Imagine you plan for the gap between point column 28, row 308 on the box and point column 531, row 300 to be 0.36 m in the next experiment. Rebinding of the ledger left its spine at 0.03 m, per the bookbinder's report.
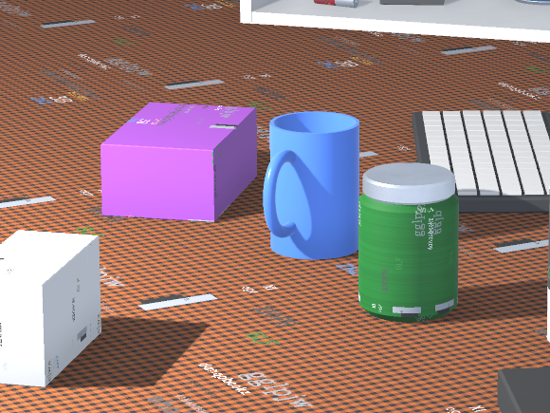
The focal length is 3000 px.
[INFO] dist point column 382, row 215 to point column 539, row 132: 0.53 m
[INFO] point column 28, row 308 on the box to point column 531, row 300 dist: 0.42 m
